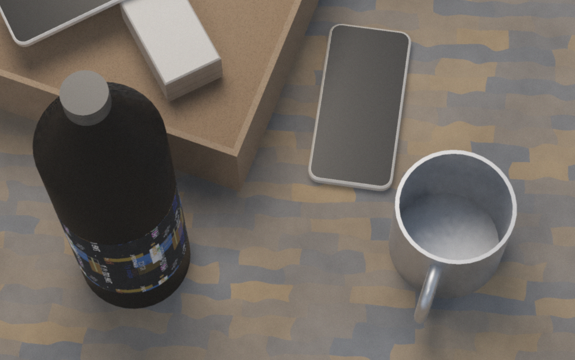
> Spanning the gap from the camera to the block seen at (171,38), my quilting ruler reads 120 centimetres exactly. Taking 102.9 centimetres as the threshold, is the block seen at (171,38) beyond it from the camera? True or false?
True.
